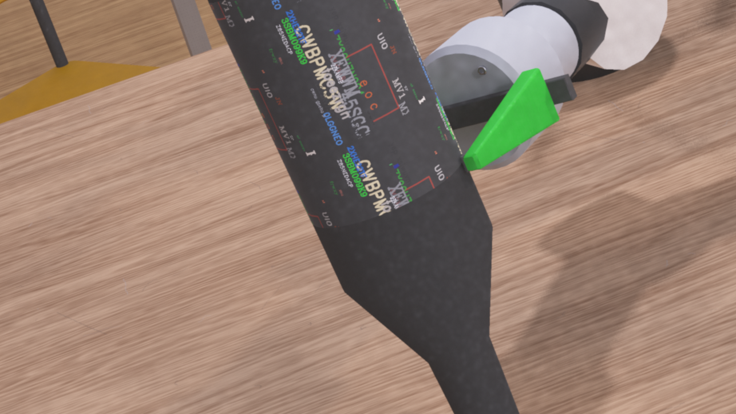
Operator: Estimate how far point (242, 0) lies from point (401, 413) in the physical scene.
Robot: about 26.9 cm
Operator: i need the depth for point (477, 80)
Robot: about 67.2 cm
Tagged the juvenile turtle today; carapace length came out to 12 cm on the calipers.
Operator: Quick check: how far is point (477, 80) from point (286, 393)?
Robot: about 22.2 cm
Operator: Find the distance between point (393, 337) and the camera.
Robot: about 79.2 cm
